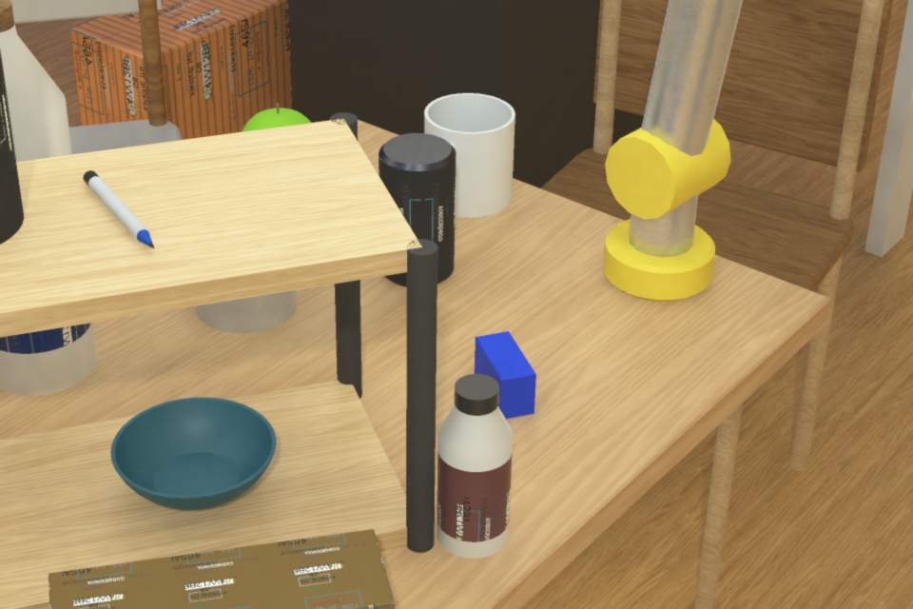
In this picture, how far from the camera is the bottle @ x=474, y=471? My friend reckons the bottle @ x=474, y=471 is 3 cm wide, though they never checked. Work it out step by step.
Real span ≈ 5.0 cm
Edges: (437, 465), (510, 466)
Apparent span = √((510 − 437)² + (466 − 465)²) = 73 px
Focal length ≈ 1660 px
Distance from the camera = focal length × real span / apparent span = 1660 × 5.0 / 73 = 113.7 cm
